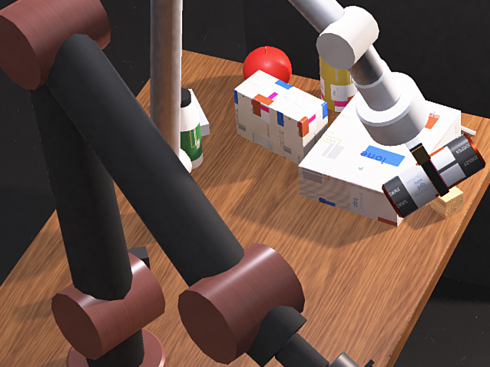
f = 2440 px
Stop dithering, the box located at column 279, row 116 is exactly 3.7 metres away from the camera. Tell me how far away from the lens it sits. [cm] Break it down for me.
Depth = 370.0 cm (your figure)
Answer: 370.0 cm
